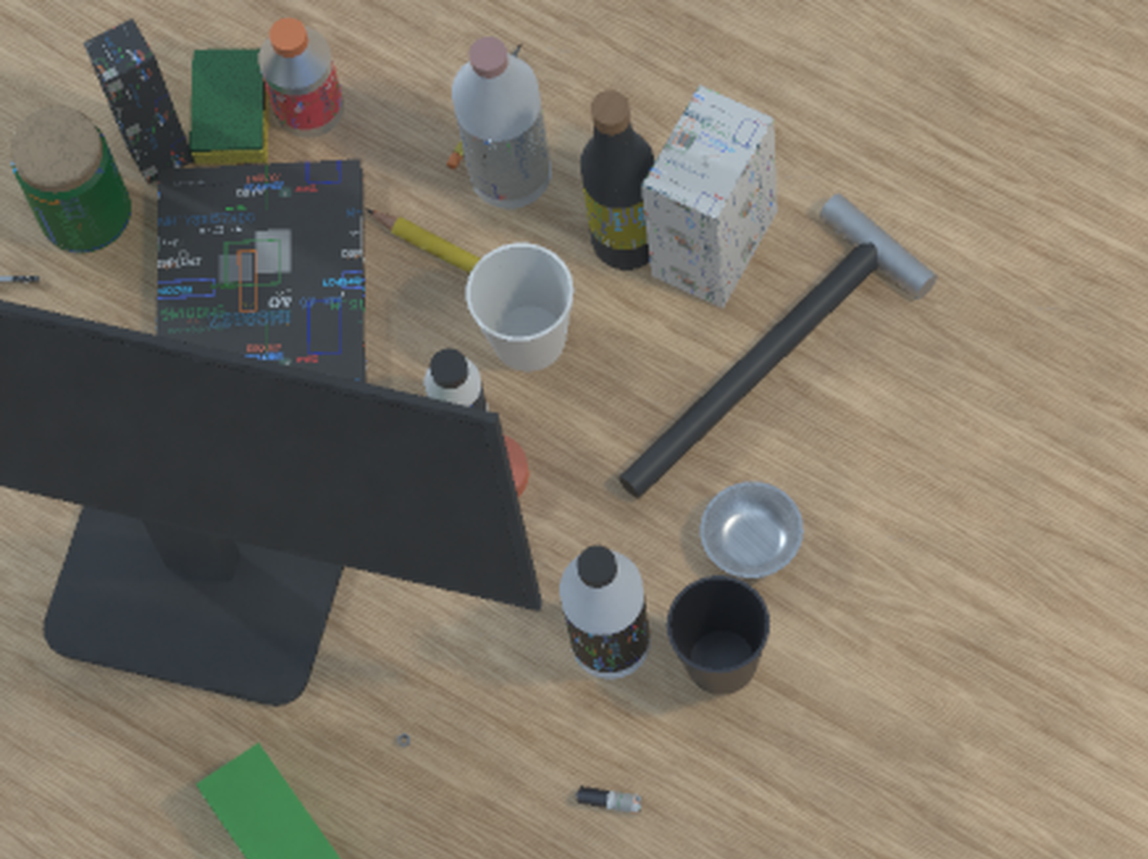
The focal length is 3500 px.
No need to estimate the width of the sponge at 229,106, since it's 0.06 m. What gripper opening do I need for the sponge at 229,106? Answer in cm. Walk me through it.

Actual size = 6.0 cm, as given
There's nothing to calculate: the width is 6.0 cm.
